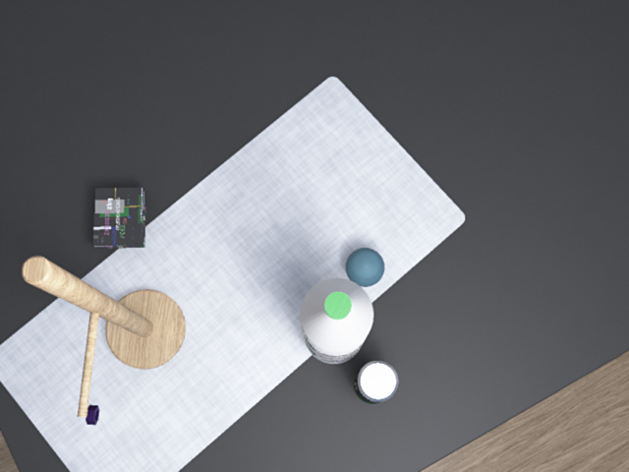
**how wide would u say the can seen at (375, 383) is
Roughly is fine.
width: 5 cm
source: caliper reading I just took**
5 cm

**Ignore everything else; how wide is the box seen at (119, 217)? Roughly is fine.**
approx. 7 cm

